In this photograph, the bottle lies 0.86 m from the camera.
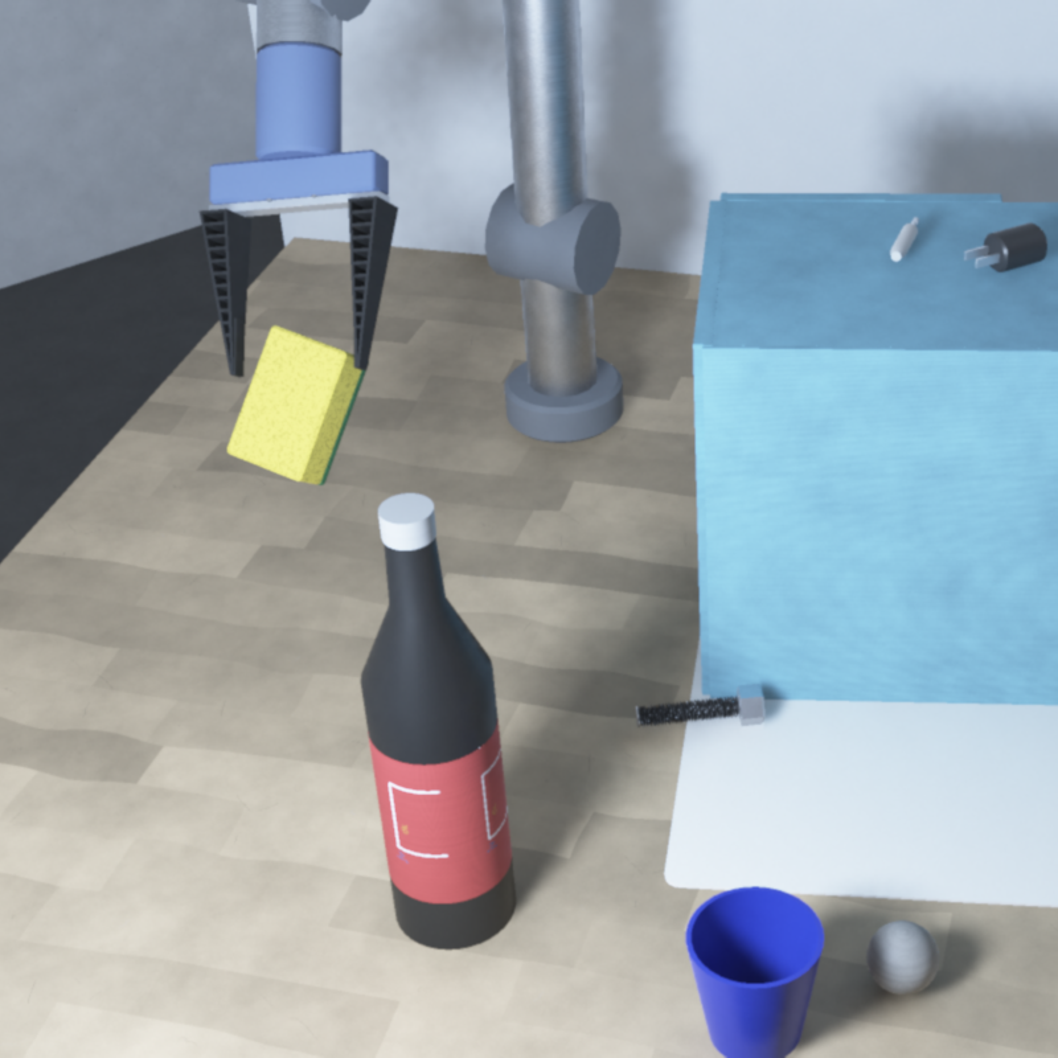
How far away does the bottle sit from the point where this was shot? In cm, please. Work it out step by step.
Distance = 86.0 cm (as stated)
No estimate is needed, so the answer is 86.0 cm.
